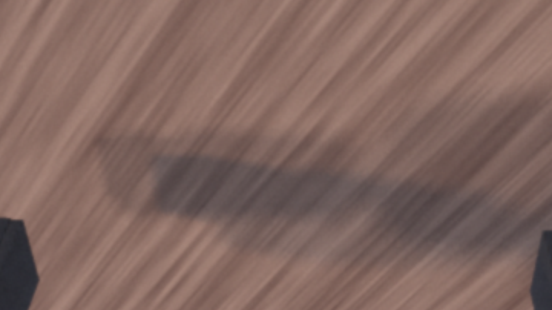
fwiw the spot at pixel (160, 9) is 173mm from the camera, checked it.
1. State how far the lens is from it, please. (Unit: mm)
The answer is 173mm.
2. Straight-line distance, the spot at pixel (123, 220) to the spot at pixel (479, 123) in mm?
84mm
